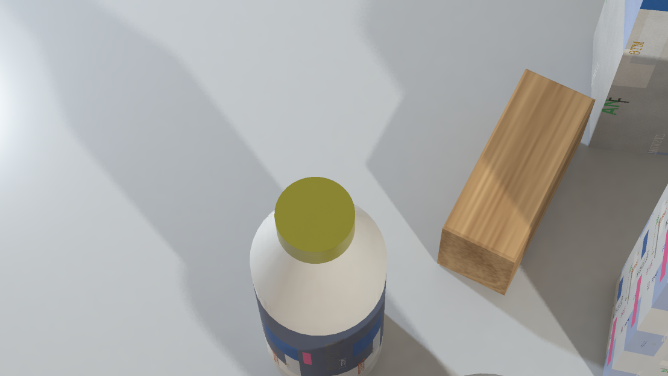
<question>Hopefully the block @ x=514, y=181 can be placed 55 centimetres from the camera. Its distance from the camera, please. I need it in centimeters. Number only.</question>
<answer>64</answer>
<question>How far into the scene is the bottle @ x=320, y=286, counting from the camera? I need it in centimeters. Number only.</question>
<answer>53</answer>
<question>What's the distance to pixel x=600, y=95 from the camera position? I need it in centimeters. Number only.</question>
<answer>67</answer>
